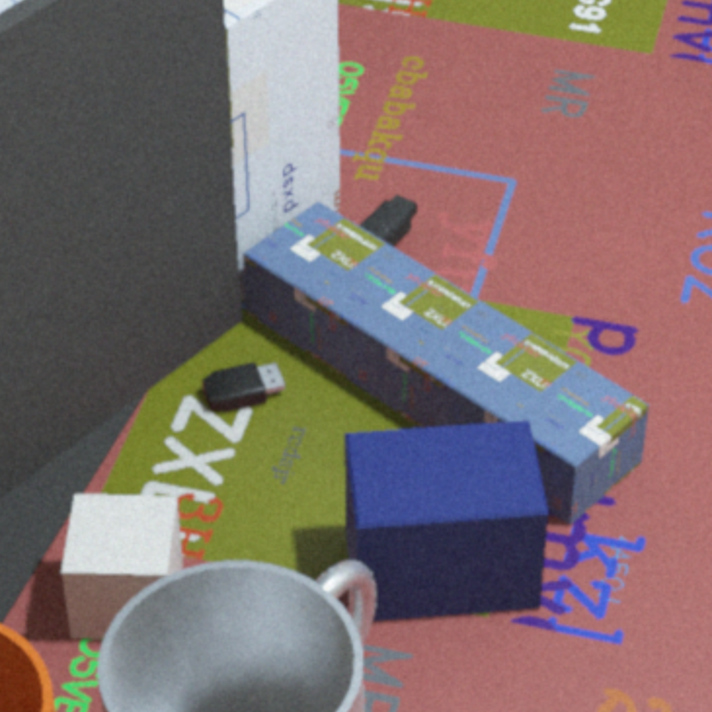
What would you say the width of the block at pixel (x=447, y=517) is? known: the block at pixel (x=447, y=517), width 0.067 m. 0.067 m
